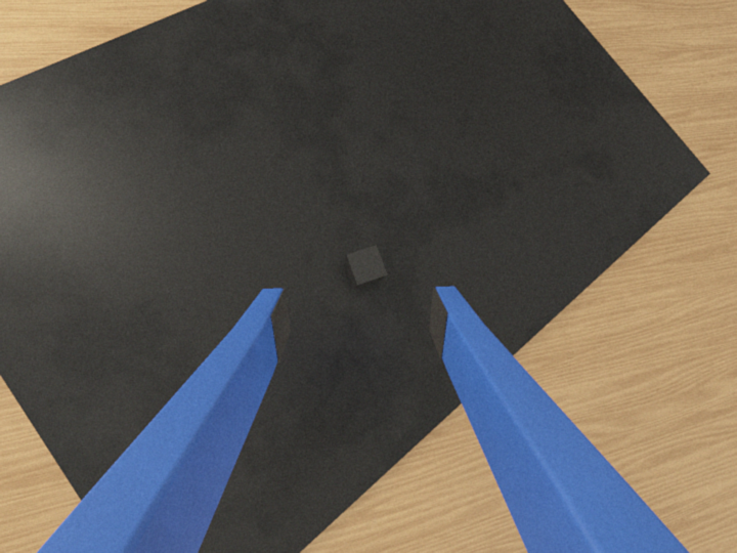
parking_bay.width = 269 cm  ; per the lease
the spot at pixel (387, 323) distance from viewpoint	21 cm.
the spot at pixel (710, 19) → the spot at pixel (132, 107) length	56 cm.
